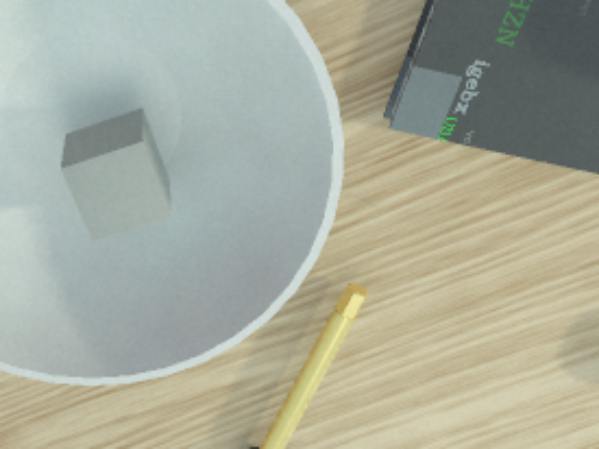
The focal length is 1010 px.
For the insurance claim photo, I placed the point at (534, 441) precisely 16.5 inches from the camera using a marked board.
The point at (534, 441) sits 16.5 inches from the camera.
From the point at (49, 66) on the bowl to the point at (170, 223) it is 2.6 inches.
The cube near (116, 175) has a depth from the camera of 12 inches.
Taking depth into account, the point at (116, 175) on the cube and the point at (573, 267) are 6.8 inches apart.
